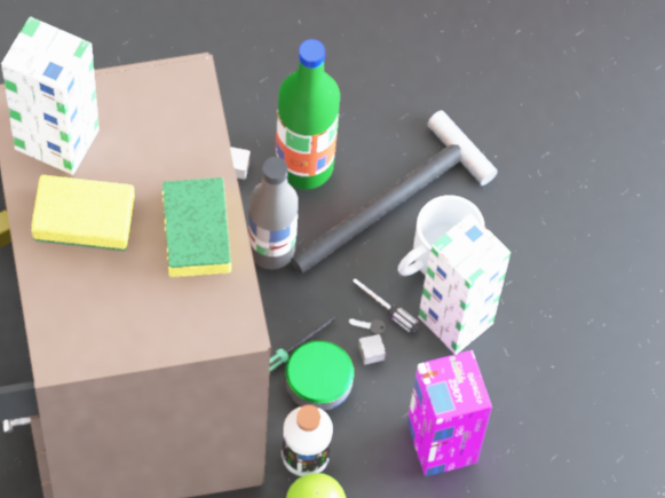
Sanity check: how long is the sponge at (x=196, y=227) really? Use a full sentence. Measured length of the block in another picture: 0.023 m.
The true length of the sponge at (x=196, y=227), not its pixel size, is 0.11 m.
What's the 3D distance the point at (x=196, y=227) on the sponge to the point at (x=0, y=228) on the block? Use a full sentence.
The vector from the point at (x=196, y=227) on the sponge to the point at (x=0, y=228) on the block has a length of 0.25 m.
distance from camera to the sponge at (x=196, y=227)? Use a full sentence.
The sponge at (x=196, y=227) has a depth from the camera of 2.85 m.
